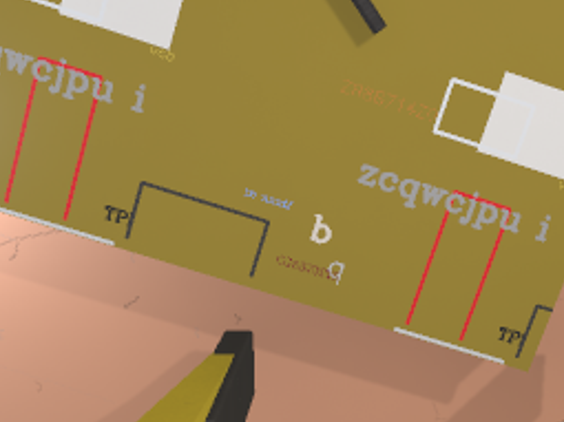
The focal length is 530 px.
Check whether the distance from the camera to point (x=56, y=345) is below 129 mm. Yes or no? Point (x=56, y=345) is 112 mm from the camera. yes
